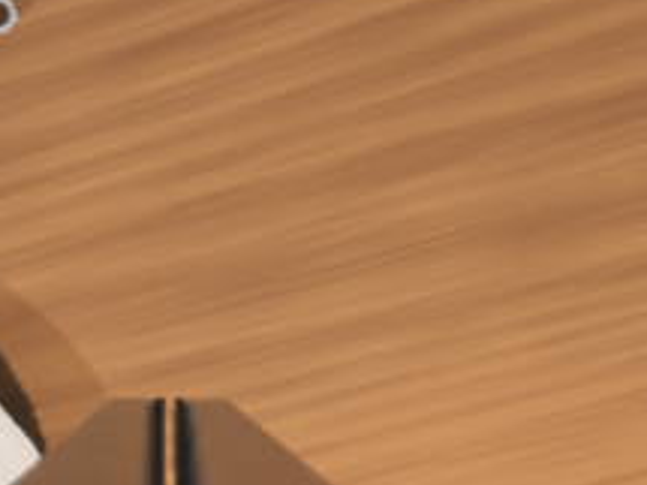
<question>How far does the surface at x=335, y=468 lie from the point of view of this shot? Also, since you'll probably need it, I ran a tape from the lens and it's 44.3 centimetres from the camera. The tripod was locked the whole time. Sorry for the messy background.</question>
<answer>44.3 centimetres</answer>
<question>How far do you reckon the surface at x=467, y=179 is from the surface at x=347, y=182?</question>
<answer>4.5 centimetres</answer>
